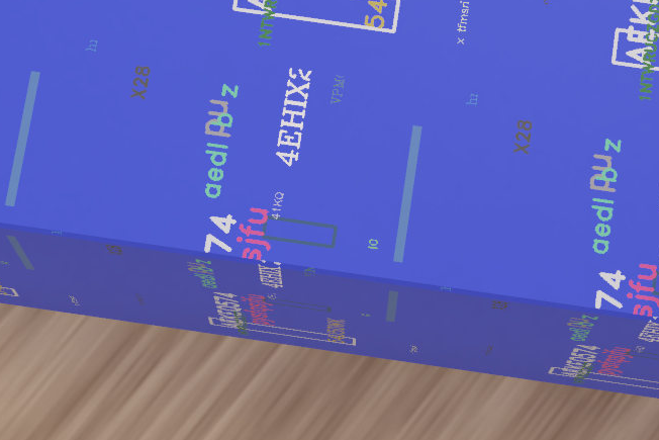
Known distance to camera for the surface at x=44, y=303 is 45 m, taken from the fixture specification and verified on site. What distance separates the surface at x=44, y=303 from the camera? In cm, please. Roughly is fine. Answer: It looks closer to 45 cm, so I'd double-check that 45 m.
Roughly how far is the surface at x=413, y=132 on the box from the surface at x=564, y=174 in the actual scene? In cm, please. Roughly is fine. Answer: 3 cm.
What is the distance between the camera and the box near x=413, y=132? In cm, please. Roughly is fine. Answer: 39 cm.
